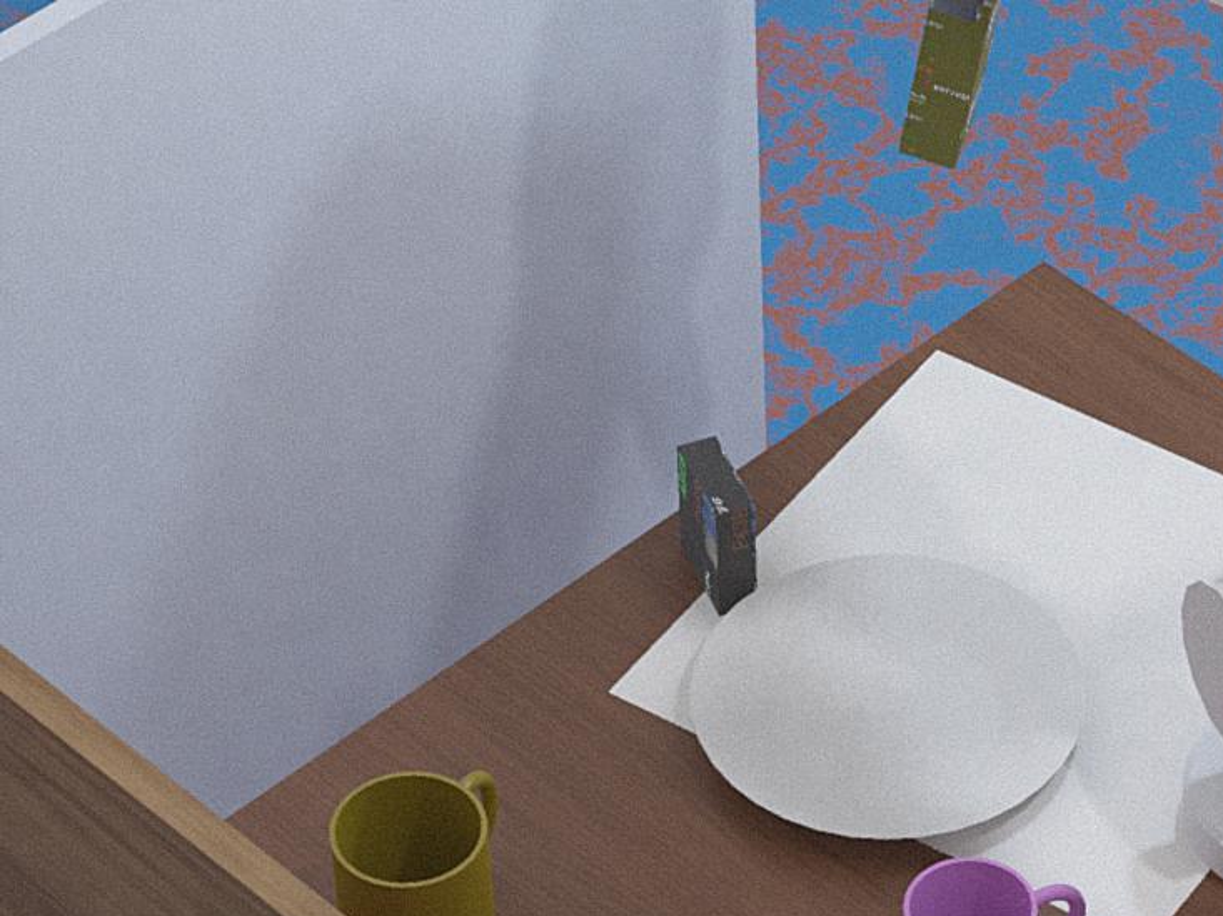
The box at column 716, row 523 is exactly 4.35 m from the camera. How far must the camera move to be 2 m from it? 2.35 m
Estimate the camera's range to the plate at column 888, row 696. 4.36 m
